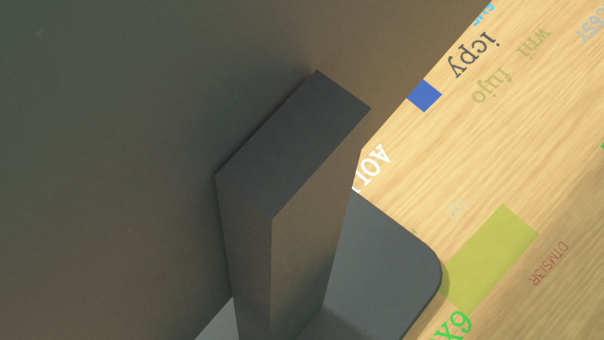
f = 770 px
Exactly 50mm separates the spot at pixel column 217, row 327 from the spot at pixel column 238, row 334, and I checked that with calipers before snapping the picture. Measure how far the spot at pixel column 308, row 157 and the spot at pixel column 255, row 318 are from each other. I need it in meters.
0.185 meters.
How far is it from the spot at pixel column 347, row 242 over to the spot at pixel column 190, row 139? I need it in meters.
0.378 meters.
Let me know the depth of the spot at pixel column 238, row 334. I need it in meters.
0.549 meters.
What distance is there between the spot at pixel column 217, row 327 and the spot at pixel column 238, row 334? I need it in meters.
0.05 meters.
